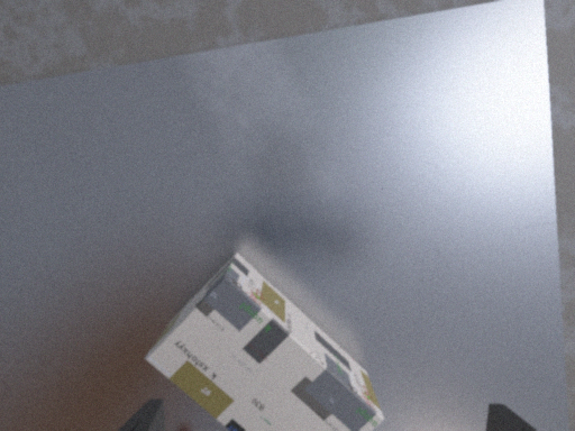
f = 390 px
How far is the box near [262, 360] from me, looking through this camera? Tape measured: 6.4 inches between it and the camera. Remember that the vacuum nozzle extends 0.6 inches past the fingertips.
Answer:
6.4 inches
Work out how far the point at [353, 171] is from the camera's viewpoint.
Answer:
7.5 inches
